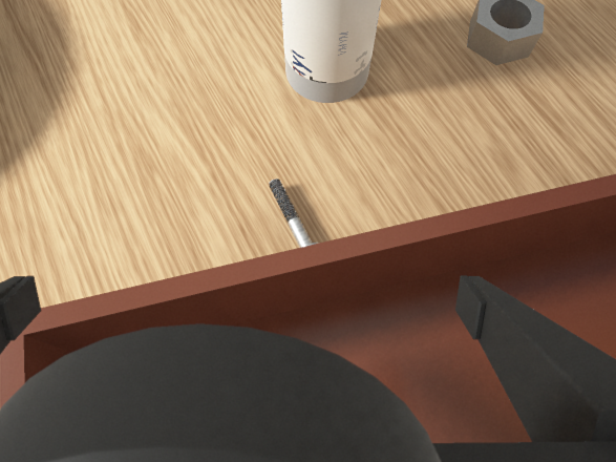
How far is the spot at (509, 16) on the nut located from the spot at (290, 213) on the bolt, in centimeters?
16.3
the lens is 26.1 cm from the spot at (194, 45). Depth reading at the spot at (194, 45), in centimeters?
26.1
